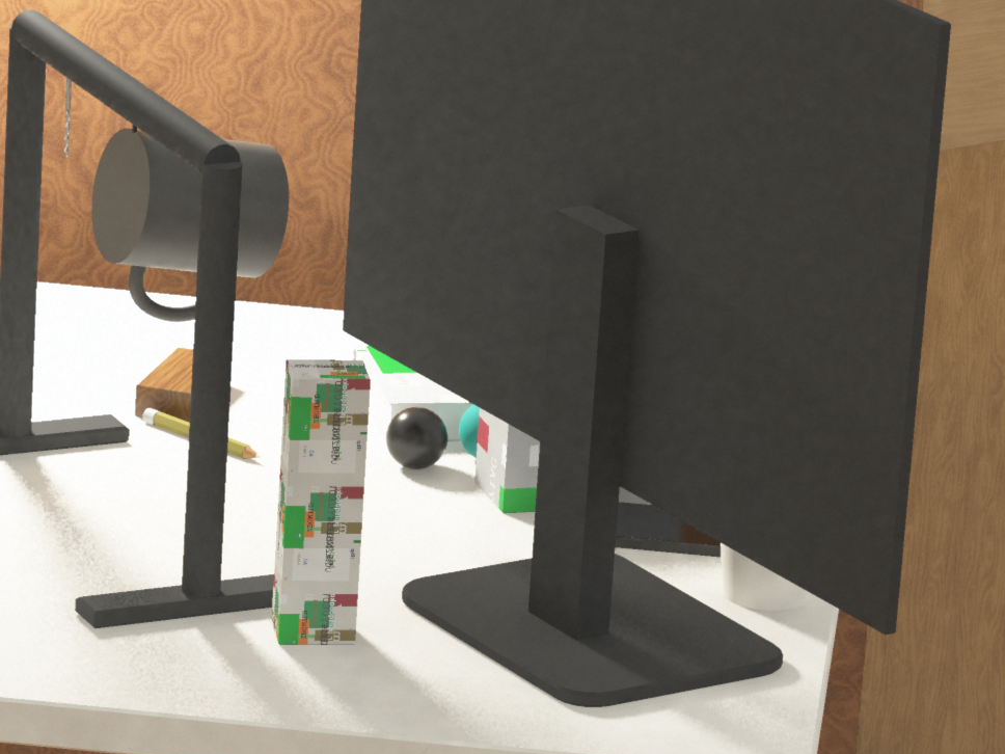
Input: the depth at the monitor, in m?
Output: 3.68 metres from the camera.
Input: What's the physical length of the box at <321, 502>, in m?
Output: About 0.18 metres.
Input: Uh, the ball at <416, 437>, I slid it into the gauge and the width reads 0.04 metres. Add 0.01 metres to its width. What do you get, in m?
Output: That comes to 0.05 metres.
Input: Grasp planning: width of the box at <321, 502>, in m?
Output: 0.05 metres
